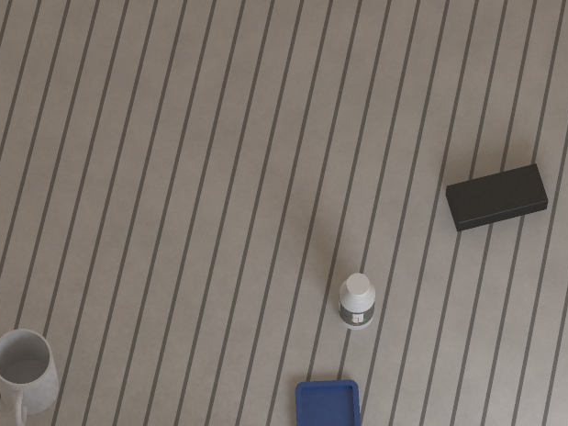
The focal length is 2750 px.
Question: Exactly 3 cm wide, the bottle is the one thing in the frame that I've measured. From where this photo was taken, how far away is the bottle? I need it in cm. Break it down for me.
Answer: Actual size = 3.0 cm, as given
Endpoints: (339, 301), (374, 301)
Apparent size = 374 - 339 = 35 px
Depth = focal length × actual size / apparent size = 2750 × 3.0 / 35 = 235.7 cm
